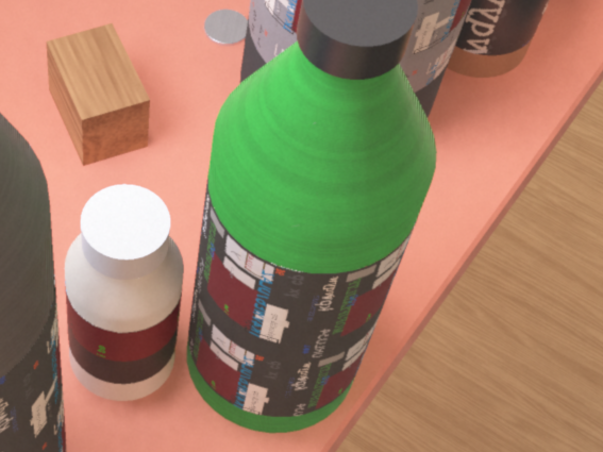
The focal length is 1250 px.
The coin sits 22.9 in from the camera.
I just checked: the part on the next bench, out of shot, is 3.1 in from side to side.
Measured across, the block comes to 1.5 in.
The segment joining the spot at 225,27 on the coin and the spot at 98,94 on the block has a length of 3.6 in.
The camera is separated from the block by 20.6 in.
